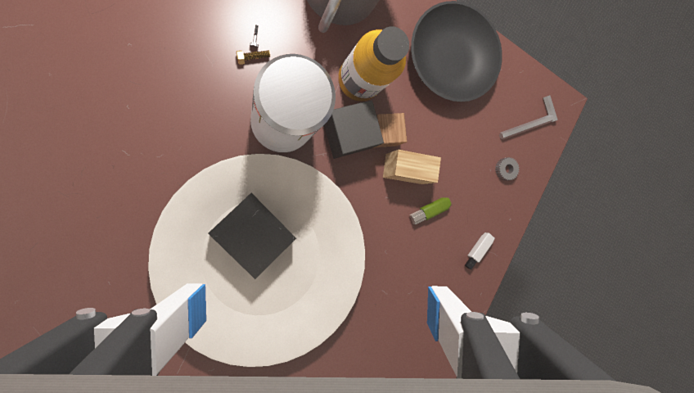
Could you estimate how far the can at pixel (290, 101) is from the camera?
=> roughly 328 mm
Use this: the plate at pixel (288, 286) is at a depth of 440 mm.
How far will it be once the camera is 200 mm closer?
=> 240 mm
